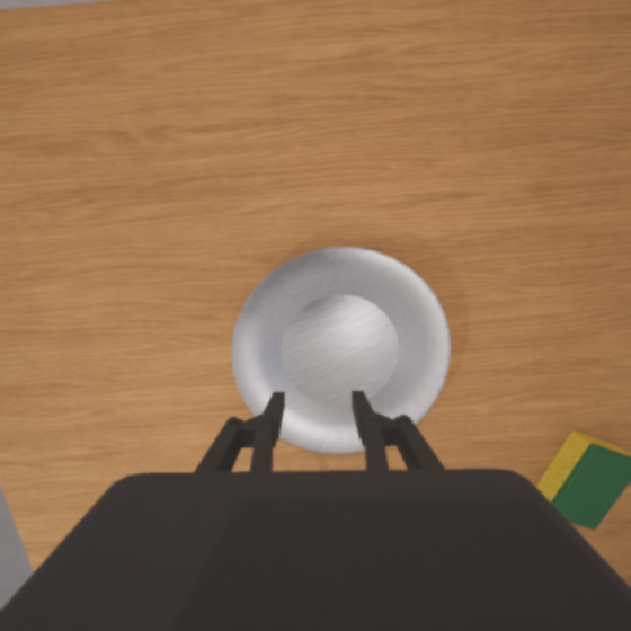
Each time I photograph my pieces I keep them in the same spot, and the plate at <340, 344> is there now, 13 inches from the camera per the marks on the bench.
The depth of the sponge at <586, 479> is 14 inches.
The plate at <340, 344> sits 13 inches from the camera.
